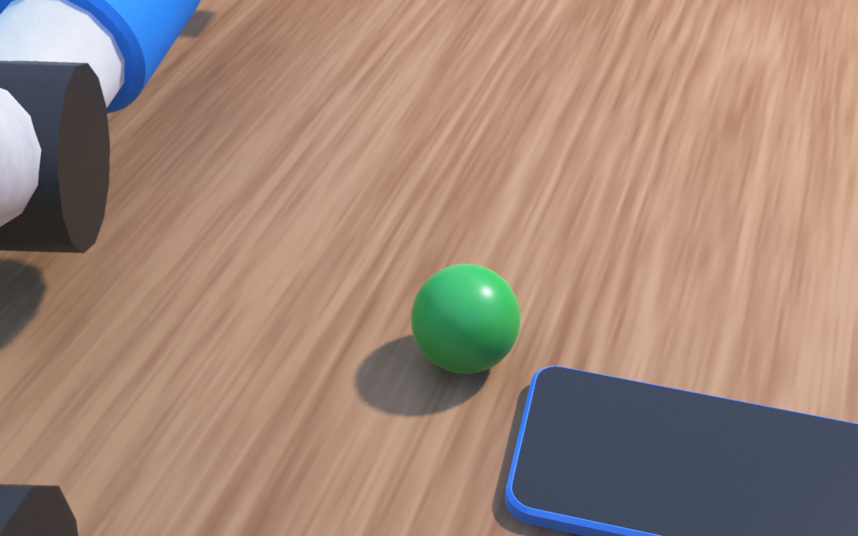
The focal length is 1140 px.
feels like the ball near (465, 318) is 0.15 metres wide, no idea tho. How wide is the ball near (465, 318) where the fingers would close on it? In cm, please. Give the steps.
Distance ≈ 43.6 cm
Edges: (411, 318), (520, 318)
Apparent size = 520 − 411 = 109 px
Physical size = distance × apparent size ÷ focal length = 43.6 × 109 ÷ 1140 = 4.2 cm
